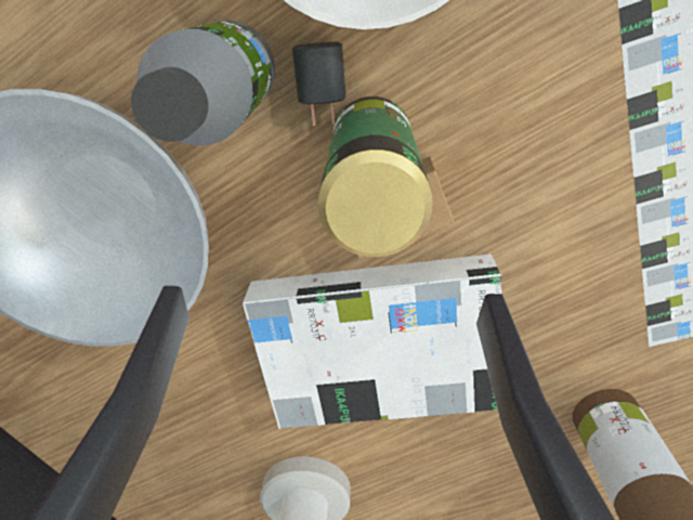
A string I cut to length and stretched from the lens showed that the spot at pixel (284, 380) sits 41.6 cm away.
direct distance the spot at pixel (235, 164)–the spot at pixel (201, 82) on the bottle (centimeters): 13.4
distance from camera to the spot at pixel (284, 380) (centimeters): 41.6
